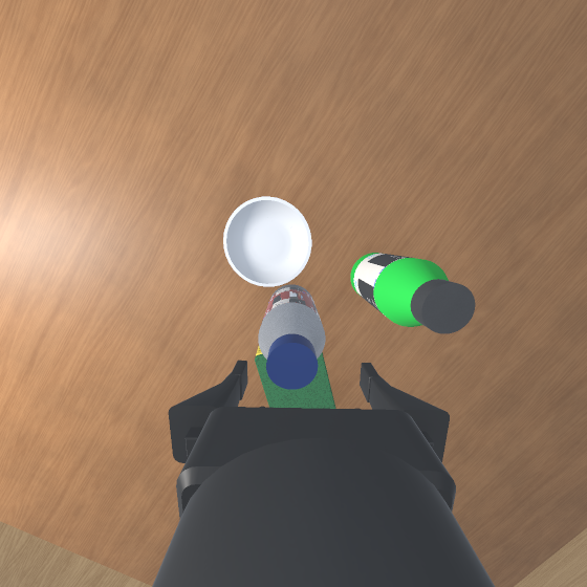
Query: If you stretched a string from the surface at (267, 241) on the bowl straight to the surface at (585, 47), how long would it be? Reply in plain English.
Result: 0.332 metres
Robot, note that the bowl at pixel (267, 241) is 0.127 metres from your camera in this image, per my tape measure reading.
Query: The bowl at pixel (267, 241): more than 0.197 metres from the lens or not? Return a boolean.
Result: False
